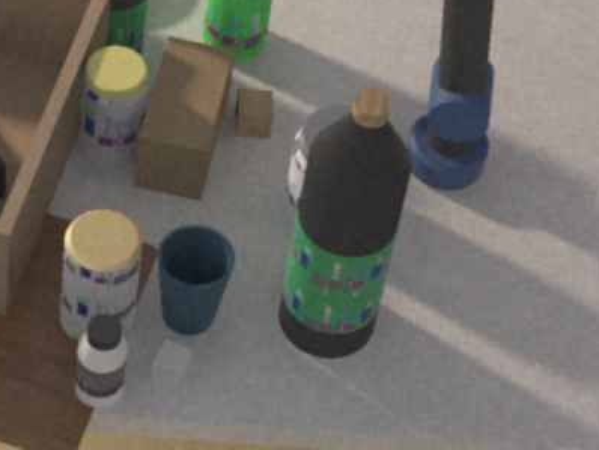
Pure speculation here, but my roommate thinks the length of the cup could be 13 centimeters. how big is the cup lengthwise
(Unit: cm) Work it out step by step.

Depth ≈ 227.4 cm
Opposite edges: (196, 225), (196, 334)
Apparent size = 334 - 225 = 109 px
Focal length ≈ 2560 px
Actual size = depth * apparent size / focal length = 227.4 * 109 / 2560 = 9.7 cm
